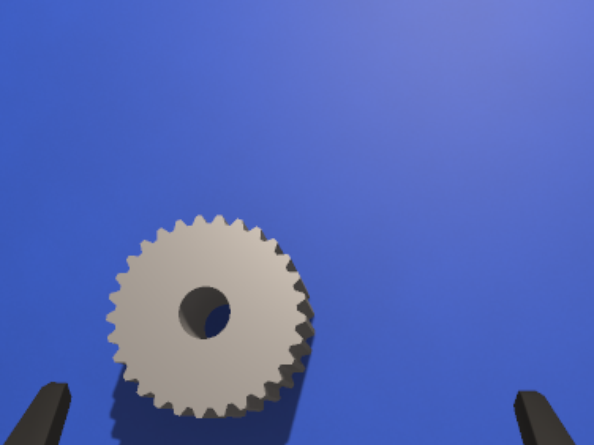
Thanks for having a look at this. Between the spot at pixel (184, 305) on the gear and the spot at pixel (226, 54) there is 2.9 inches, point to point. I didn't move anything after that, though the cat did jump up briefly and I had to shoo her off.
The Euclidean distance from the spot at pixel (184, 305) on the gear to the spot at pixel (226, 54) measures 2.9 inches.
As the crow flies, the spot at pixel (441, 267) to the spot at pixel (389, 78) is 2 inches.
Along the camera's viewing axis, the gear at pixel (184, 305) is 5.7 inches out.
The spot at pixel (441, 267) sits 6.4 inches from the camera.
